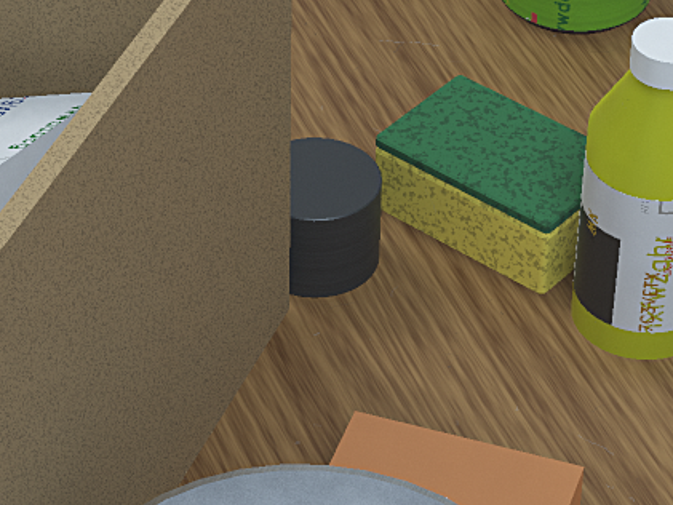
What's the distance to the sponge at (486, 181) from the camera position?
119.8 centimetres
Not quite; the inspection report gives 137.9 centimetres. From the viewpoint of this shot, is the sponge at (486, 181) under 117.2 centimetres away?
no
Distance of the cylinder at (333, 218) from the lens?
135 centimetres
